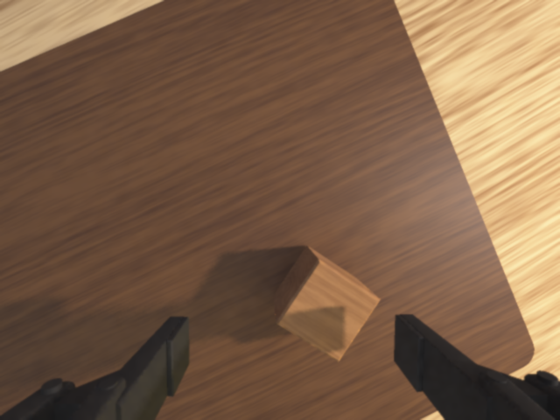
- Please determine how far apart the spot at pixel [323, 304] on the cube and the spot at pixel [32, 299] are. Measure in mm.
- 183 millimeters.
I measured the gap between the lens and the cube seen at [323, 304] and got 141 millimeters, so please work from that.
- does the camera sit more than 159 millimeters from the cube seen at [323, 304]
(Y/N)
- N.
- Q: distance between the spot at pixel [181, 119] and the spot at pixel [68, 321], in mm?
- 149 millimeters.
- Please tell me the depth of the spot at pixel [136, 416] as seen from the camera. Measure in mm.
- 79 millimeters.
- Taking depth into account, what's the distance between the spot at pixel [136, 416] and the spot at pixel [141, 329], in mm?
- 111 millimeters.
